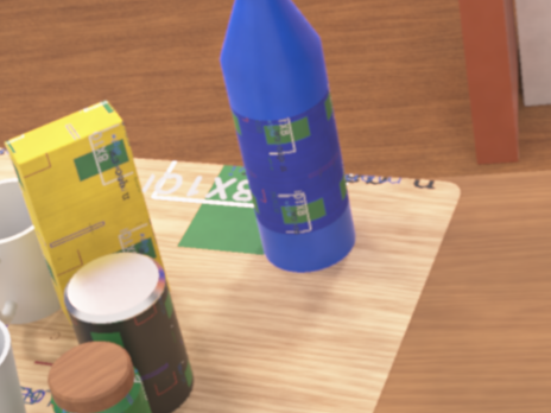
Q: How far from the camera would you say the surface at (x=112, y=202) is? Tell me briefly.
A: Close to 1.178 m.
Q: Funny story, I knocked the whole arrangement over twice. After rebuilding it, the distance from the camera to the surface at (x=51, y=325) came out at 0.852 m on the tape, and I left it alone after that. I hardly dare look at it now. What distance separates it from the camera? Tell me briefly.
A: The depth is 0.852 m.
